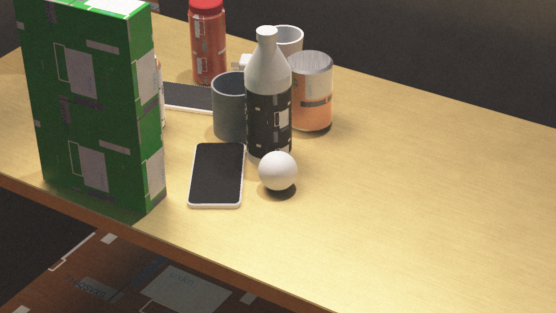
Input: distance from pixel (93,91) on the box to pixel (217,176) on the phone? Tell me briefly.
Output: Roughly 0.8 ft.
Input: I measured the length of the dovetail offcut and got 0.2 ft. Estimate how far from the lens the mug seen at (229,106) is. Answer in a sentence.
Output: The camera is 5.2 ft from the mug seen at (229,106).
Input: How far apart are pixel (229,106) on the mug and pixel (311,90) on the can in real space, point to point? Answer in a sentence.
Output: My estimate is 0.4 ft.
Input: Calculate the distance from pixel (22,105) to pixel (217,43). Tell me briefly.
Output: About 1.1 ft, straight-line.
